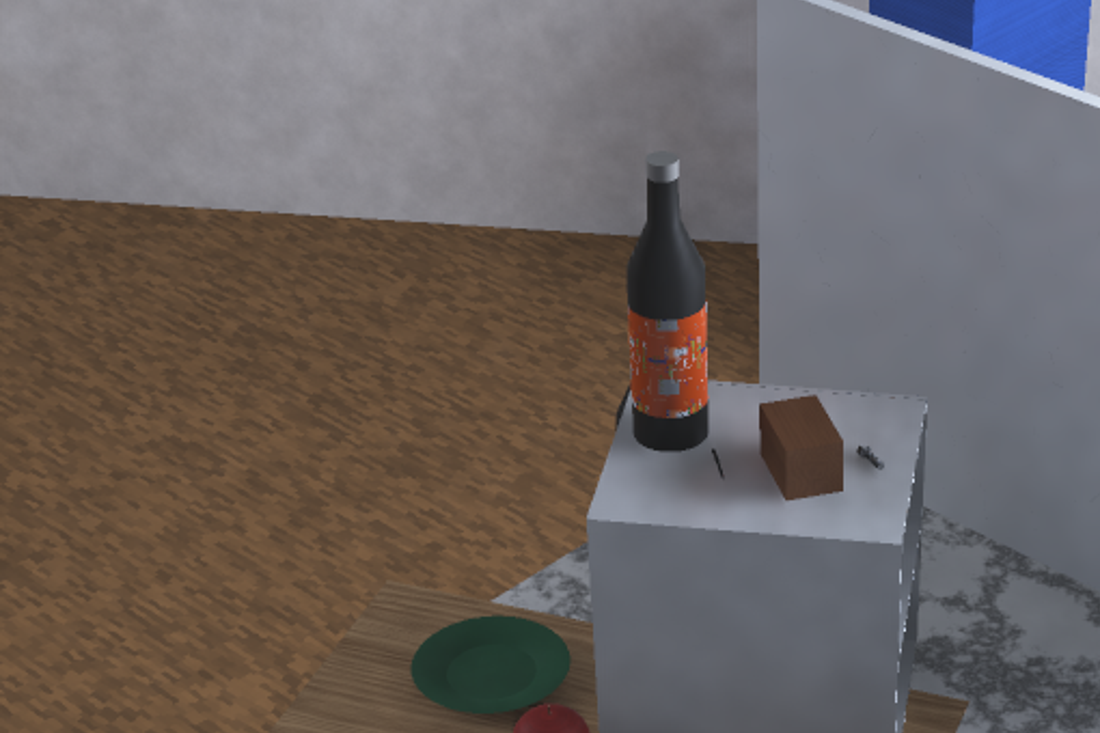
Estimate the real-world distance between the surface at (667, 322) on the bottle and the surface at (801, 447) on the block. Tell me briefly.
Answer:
Around 0.18 m.
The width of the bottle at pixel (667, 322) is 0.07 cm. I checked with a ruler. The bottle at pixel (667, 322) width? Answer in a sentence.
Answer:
That 0.07 cm doesn't fit this picture. I'd estimate 0.07 m.
